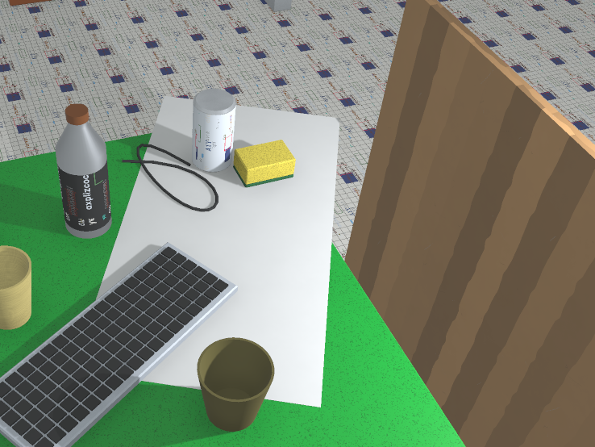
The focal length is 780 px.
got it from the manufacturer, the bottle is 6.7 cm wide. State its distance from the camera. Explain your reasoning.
Real span ≈ 6.7 cm (as stated)
Opposite edges: (58, 174), (107, 167)
Span in pixels = √((107 − 58)² + (174 − 167)²) = 49 px
Distance from the camera = focal length × real span ÷ span in pixels = 780 × 6.7 ÷ 49 = 106.7 cm
